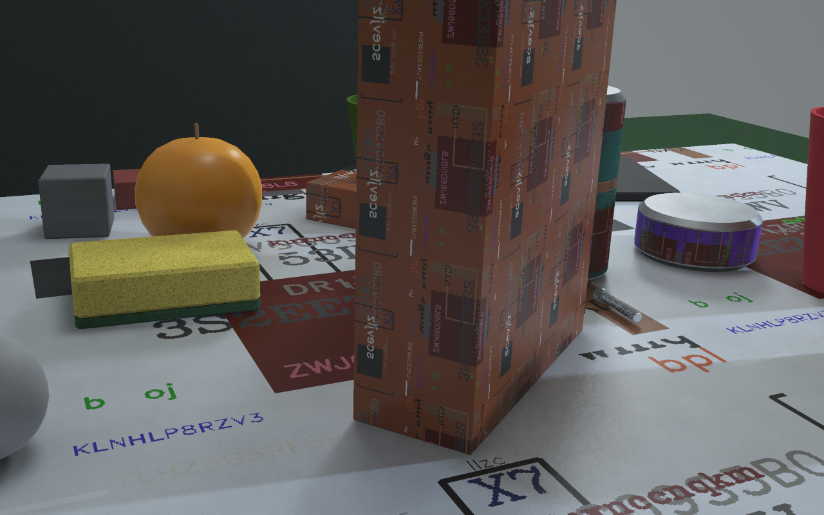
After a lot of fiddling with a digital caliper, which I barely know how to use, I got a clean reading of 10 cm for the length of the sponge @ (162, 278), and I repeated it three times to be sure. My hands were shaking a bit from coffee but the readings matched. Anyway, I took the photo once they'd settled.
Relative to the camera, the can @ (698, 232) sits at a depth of 59.9 cm.
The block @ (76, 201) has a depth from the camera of 62.4 cm.
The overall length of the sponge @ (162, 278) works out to 10 cm.
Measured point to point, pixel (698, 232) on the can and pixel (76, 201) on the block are 42.5 cm apart.
